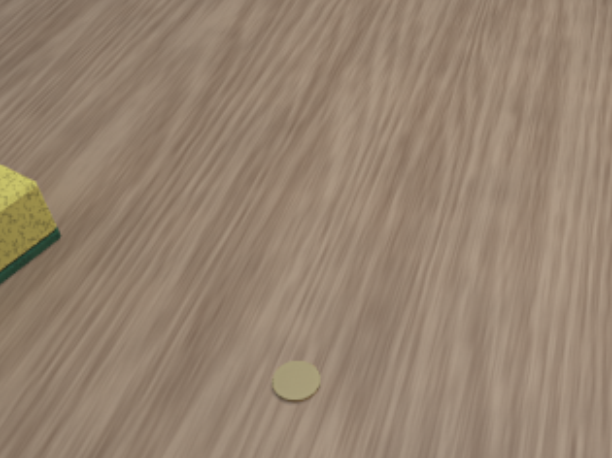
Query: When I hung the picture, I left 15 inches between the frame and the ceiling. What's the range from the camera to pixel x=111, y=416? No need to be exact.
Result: around 12 inches
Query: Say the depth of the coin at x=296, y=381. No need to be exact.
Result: around 12 inches
